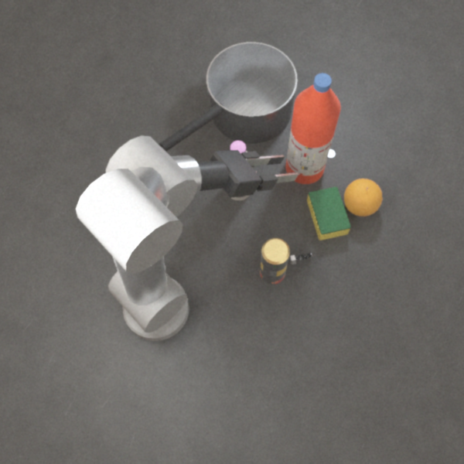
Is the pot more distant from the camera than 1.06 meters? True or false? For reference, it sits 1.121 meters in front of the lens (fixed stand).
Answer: True
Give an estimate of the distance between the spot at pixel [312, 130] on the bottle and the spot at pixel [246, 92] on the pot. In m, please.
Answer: I get 0.294 meters.
